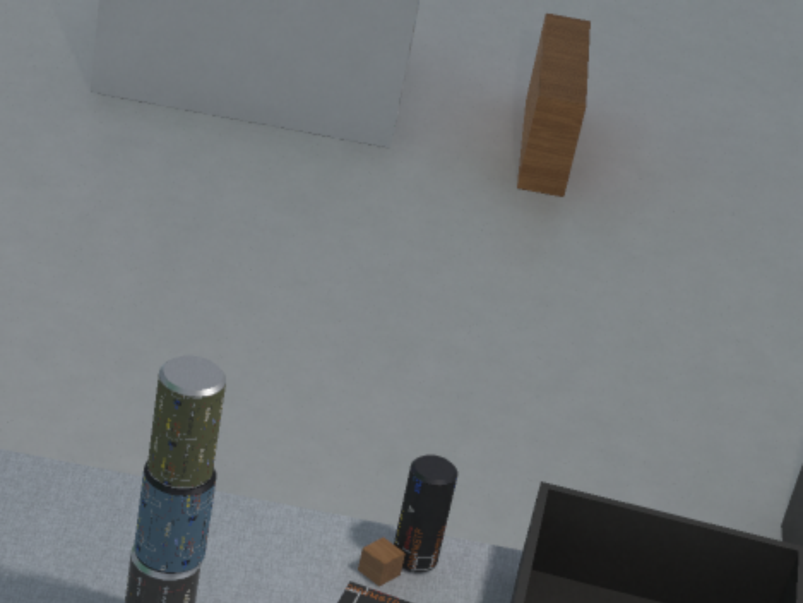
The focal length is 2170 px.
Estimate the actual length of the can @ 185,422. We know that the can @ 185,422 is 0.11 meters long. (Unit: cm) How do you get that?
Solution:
Physical size = 11.0 cm (as stated)
So the length is 11.0 cm.
